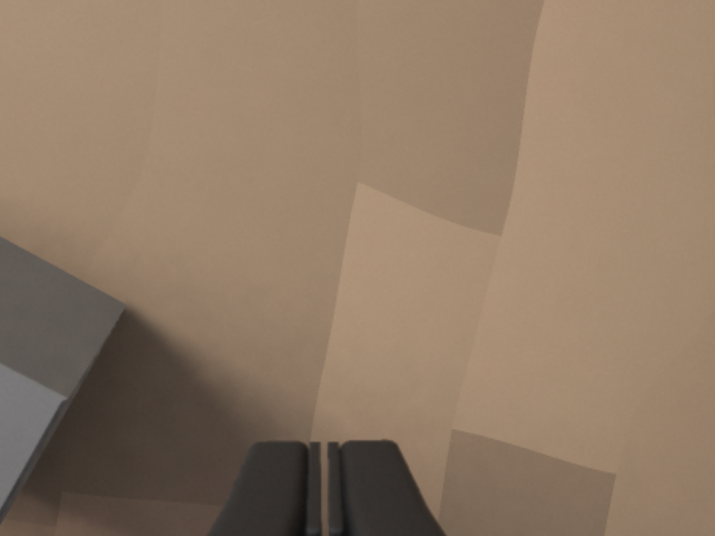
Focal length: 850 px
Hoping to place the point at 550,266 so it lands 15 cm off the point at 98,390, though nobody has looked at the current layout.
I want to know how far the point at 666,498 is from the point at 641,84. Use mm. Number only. 109
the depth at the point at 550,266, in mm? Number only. 212
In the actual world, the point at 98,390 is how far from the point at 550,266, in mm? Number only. 116
